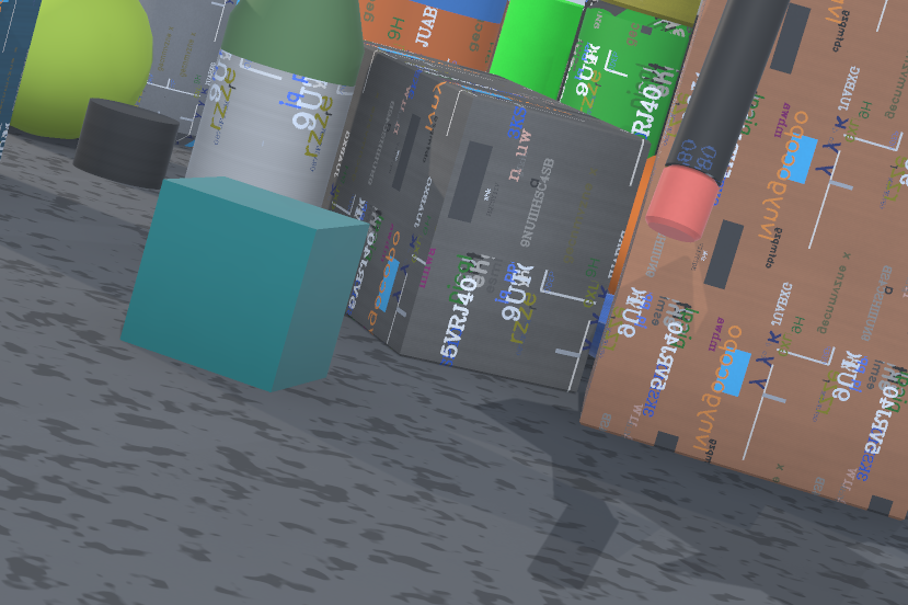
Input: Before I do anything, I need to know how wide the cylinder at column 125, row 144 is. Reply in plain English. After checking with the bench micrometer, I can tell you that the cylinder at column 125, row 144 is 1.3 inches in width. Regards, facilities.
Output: Based on your figure, 1.3 inches.
